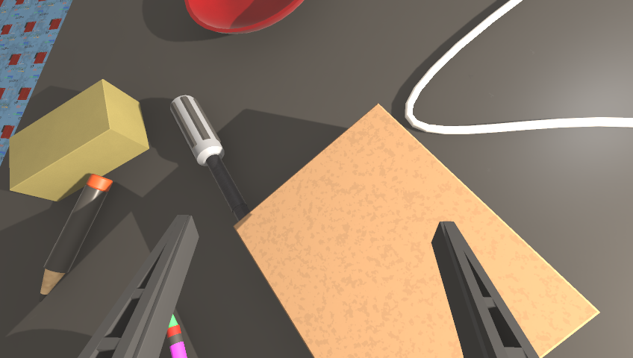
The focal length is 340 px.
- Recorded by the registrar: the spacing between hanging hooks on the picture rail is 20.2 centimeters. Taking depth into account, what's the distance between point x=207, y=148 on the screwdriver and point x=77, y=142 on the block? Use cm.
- Looks like 9.4 centimeters.
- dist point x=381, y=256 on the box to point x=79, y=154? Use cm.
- Straight line: 21.7 centimeters.
